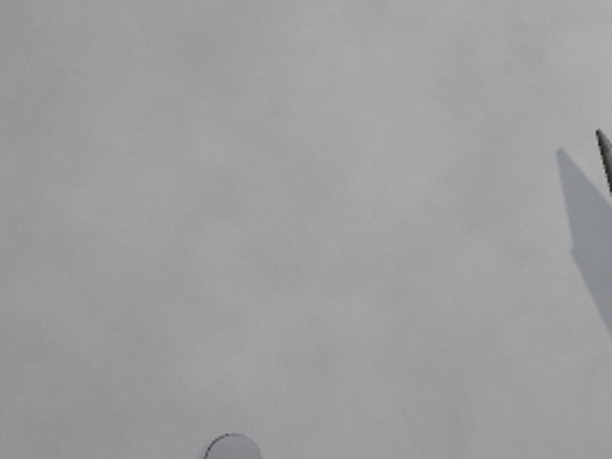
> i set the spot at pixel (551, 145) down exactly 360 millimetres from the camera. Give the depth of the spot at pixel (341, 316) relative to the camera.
311 millimetres
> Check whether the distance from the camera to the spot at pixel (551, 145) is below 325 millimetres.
no
